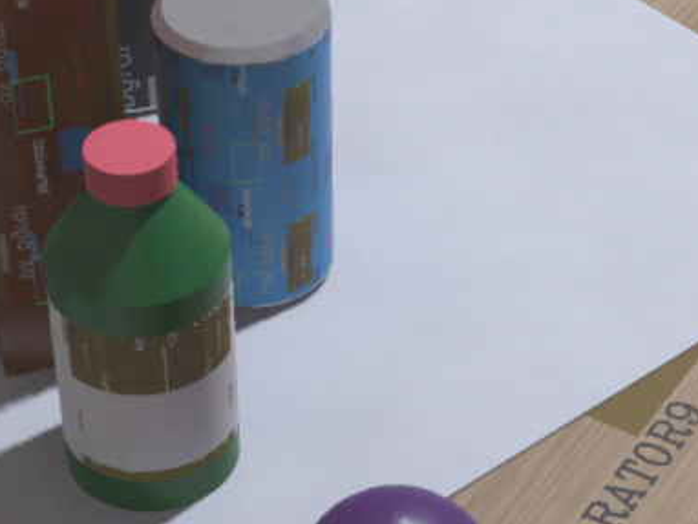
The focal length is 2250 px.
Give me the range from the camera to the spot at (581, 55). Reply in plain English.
It's about 1.008 m away.
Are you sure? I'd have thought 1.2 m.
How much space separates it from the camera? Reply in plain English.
I'd estimate 1.008 m.
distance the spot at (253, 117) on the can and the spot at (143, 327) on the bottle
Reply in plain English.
0.111 m or so.
